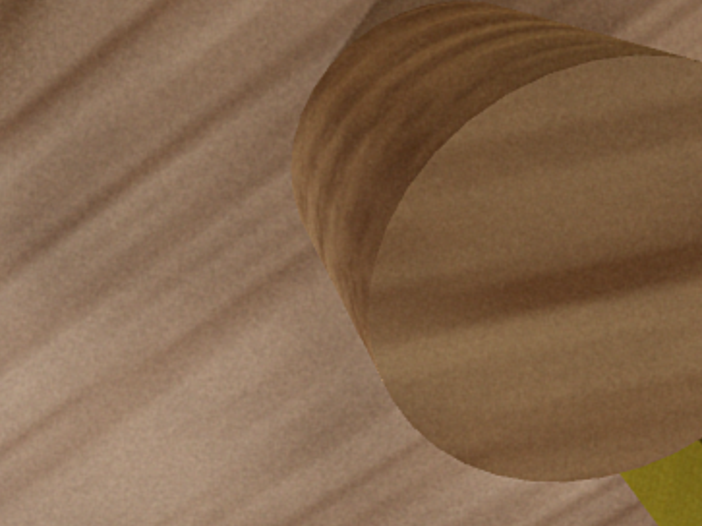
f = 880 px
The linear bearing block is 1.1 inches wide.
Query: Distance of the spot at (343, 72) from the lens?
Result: Somewhere near 3.5 inches.
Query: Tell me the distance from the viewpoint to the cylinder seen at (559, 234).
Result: Around 2.6 inches.
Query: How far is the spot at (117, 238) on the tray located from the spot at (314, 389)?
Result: I'd say 1.2 inches.
